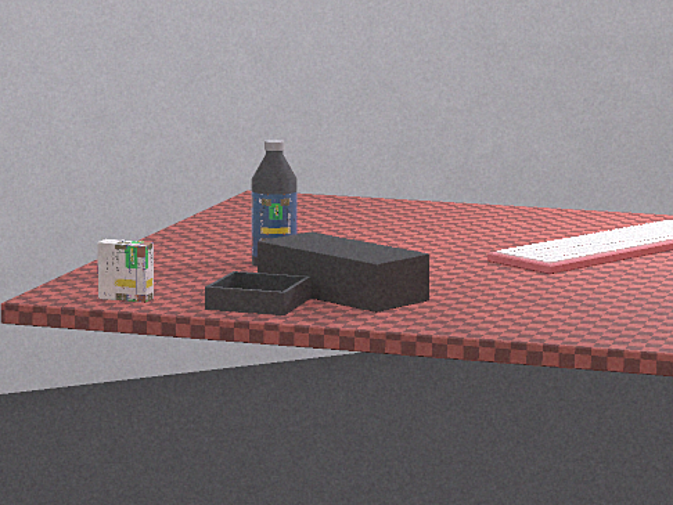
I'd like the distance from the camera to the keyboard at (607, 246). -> 339 cm
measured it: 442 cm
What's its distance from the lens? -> 442 cm
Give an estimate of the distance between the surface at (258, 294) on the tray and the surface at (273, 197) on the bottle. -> 42 cm
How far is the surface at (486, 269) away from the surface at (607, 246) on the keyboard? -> 28 cm
